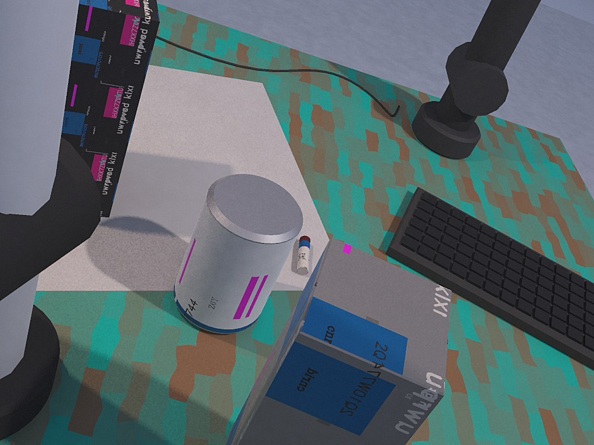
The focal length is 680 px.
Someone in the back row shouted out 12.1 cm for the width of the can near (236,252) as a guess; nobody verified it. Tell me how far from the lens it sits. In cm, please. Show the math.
Physical size ≈ 7.0 cm
Edges: (191, 237), (280, 271)
Size in the image = √((280 − 191)² + (271 − 237)²) = 95 px
Depth = focal length × physical size / size in the image = 680 × 7.0 / 95 = 50.1 cm
